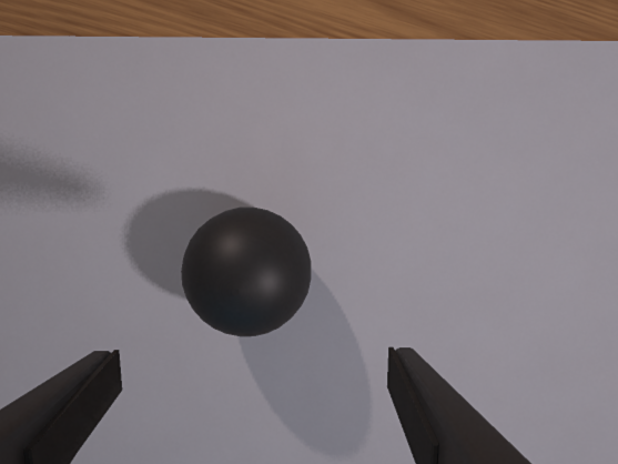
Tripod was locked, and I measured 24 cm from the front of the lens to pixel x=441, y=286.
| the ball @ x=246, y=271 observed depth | 18 cm |
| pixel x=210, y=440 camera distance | 26 cm |
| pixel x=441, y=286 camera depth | 24 cm |
